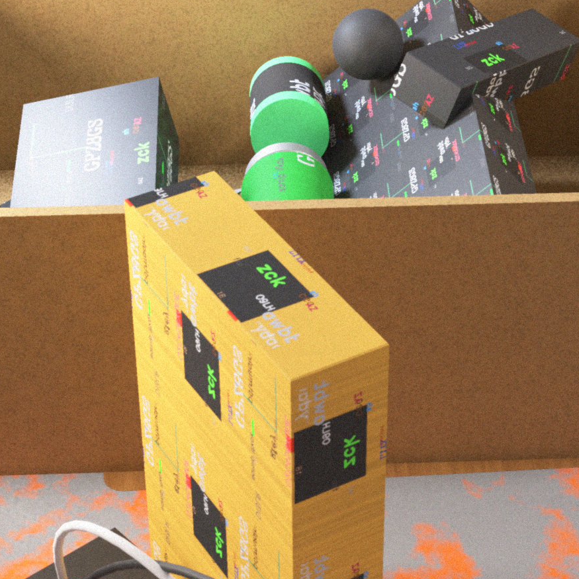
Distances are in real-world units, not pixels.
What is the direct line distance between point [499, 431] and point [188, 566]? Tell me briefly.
10.9 inches
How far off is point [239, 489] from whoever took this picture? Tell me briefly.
The camera is 39.7 inches from point [239, 489].
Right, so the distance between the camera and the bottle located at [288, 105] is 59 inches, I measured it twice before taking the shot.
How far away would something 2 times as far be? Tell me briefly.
Going by the figure you gave, it's 118 inches.
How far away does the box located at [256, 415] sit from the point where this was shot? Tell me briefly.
39.7 inches from the camera.
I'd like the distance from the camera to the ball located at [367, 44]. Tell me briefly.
That's 59.6 inches.
